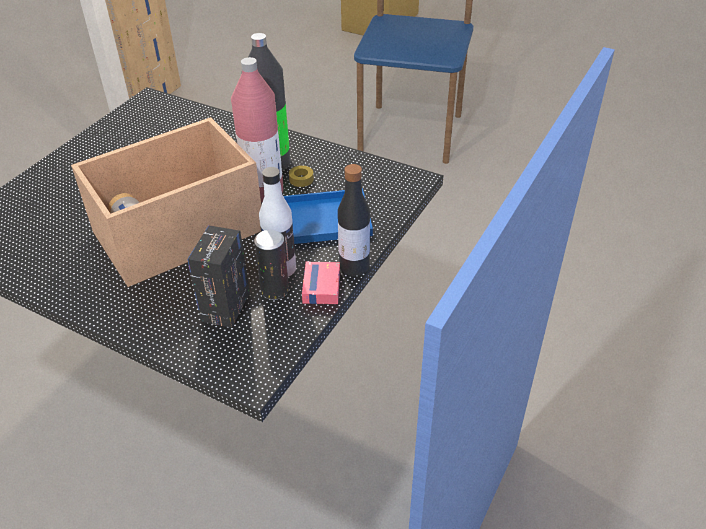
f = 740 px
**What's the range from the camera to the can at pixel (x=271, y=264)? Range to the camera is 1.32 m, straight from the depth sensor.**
Based on your figure, 1.32 m.

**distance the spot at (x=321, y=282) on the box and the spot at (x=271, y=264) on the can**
Straight line: 0.11 m.

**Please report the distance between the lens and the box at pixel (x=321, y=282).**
Depth: 1.38 m.

